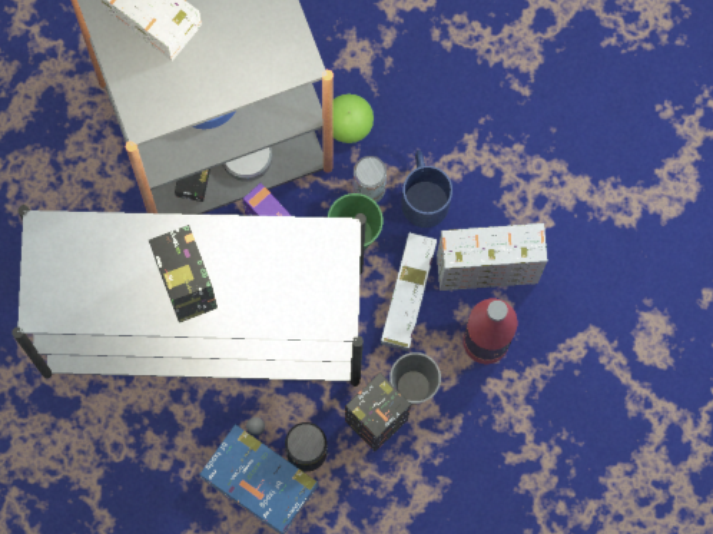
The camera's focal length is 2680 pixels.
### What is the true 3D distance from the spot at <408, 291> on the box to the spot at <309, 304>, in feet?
Approximately 1.4 feet.

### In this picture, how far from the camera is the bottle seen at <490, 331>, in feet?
Its depth is about 13.6 feet.

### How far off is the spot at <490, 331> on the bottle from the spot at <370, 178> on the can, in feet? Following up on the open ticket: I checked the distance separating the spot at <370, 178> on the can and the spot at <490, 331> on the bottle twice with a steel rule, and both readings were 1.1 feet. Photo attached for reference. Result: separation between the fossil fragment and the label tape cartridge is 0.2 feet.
Using the given value, 1.1 feet.

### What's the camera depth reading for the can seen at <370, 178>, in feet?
The camera is 14.1 feet from the can seen at <370, 178>.

